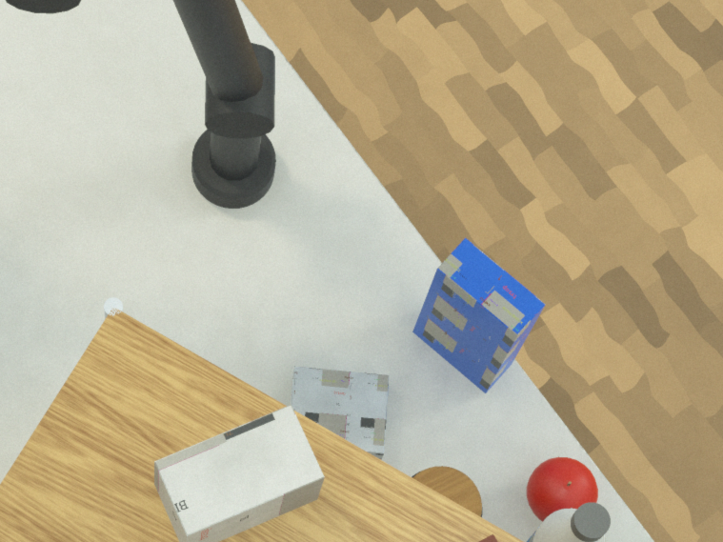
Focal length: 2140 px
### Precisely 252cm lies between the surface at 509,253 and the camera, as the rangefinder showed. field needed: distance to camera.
No need to estimate: it's 252cm.

